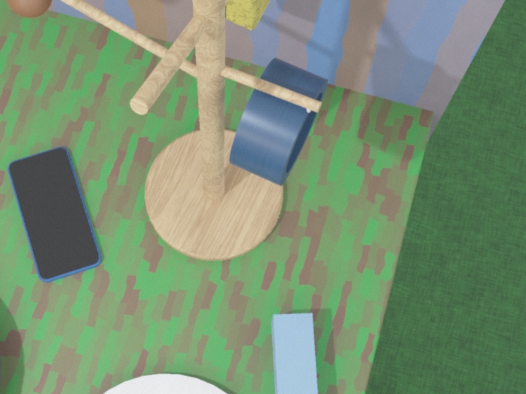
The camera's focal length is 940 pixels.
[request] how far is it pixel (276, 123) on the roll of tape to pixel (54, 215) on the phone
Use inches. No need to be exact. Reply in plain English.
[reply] approx 15 inches
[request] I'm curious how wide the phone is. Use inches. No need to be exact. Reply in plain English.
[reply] 3 inches wide.
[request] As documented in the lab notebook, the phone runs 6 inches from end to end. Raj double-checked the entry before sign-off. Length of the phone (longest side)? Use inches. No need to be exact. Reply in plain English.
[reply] 6 inches.
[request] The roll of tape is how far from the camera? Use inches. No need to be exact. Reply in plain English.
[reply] The depth is 31 inches.
